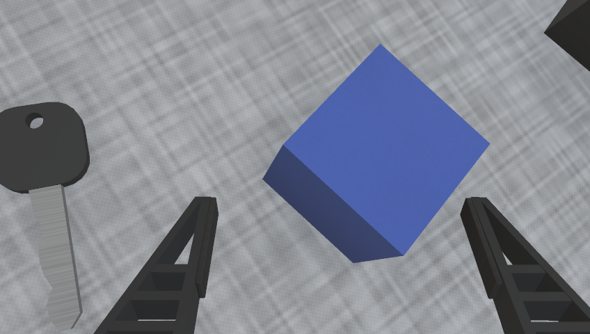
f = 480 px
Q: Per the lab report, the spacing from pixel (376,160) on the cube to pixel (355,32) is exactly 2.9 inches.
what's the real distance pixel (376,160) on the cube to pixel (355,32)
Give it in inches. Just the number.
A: 2.9
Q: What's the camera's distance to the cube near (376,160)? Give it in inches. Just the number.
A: 4.9
